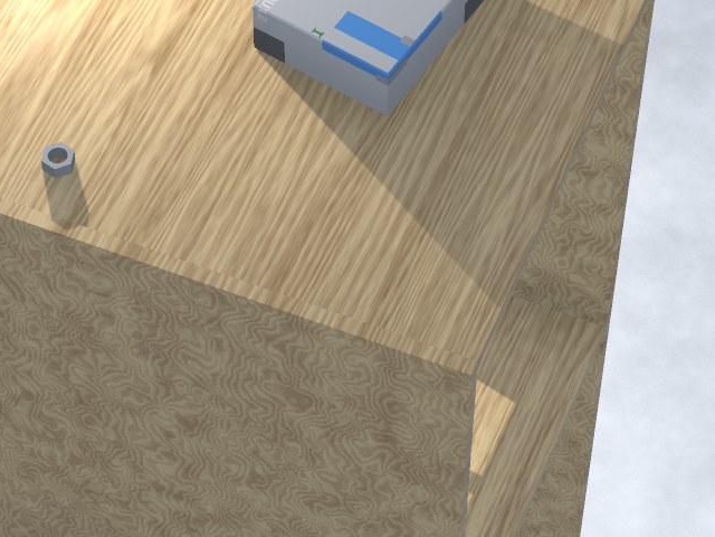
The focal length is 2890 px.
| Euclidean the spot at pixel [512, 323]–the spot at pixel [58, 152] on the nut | 361 millimetres |
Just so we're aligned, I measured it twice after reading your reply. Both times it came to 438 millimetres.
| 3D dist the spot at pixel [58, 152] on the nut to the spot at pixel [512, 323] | 438 millimetres |
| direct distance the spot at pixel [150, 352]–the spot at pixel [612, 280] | 384 millimetres |
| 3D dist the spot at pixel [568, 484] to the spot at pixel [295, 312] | 603 millimetres |
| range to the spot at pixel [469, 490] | 1768 millimetres |
